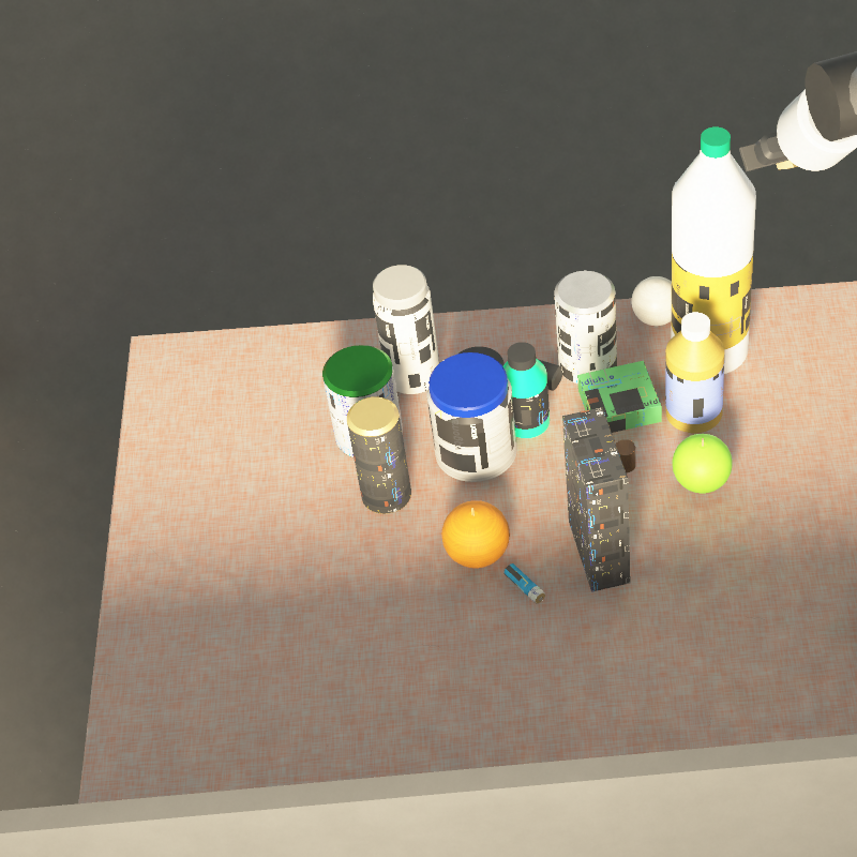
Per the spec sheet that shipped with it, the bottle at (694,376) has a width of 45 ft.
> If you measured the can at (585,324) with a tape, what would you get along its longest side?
about 0.4 ft
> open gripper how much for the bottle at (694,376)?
Roughly 0.2 ft. The 45 ft figure must have the wrong number or unit.
